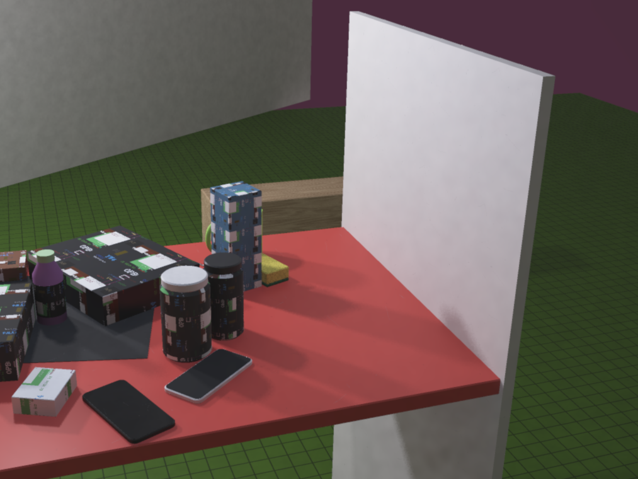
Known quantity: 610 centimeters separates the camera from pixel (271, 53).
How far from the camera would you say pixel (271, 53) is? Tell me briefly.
The depth is 610 centimeters.
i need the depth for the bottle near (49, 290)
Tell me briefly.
Depth: 143 centimeters.
